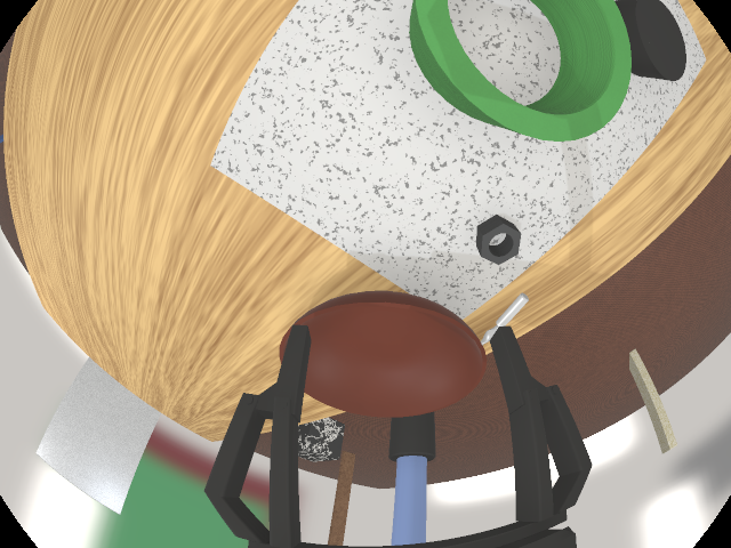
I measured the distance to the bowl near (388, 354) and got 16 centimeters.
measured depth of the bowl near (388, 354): 16 centimeters
